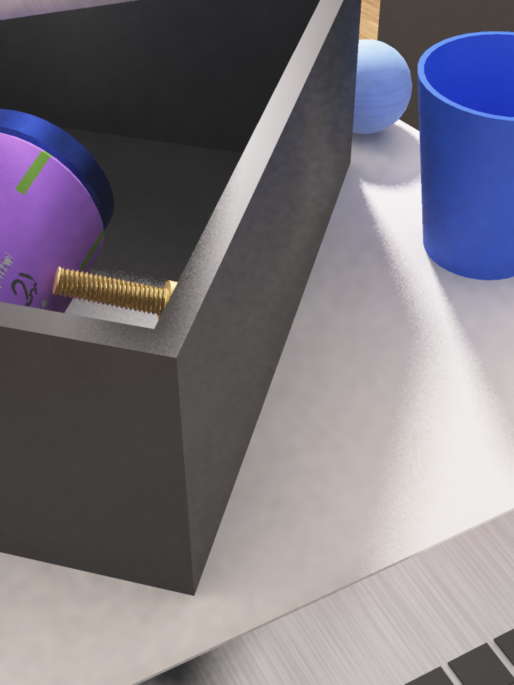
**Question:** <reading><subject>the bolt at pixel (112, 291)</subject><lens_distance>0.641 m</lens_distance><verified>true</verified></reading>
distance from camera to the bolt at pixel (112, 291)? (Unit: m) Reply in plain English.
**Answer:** The bolt at pixel (112, 291) is at a depth of 0.641 metres.

